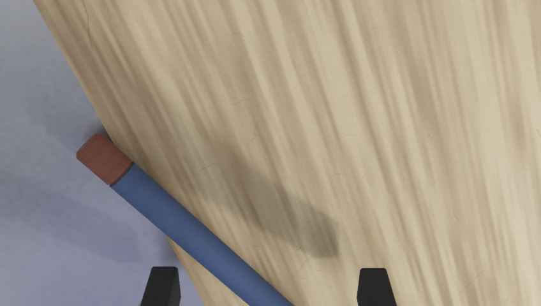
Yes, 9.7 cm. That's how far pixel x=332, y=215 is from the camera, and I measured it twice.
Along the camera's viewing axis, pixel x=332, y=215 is 9.7 cm out.
